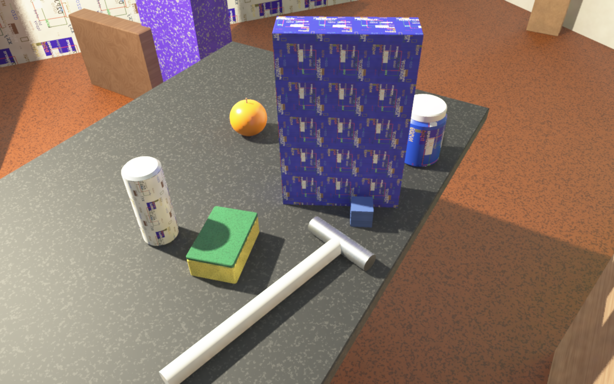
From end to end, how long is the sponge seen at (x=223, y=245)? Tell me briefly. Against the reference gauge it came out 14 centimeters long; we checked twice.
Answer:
It's 14 centimeters long.
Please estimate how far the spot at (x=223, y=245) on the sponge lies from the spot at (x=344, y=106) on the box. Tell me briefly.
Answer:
32.2 centimeters
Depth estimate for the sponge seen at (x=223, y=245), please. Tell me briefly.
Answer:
The camera is 84.4 centimeters from the sponge seen at (x=223, y=245).
